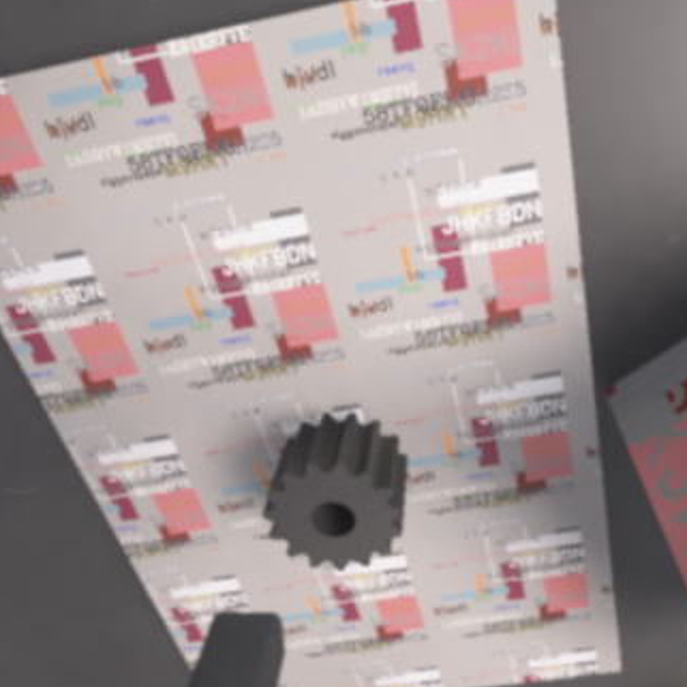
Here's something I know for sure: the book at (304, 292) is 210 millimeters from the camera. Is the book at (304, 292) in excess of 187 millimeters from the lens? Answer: yep
